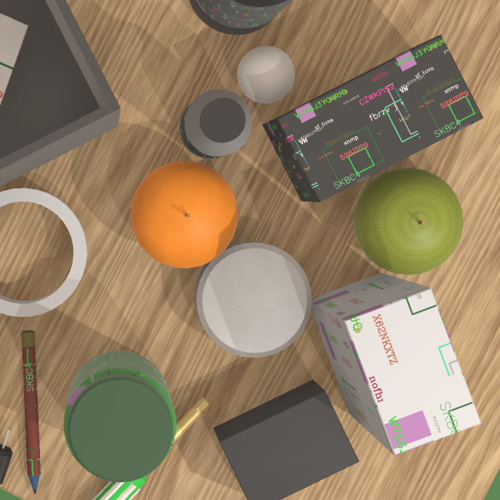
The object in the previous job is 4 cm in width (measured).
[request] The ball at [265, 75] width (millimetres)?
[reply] 42
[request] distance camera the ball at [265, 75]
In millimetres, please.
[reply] 941
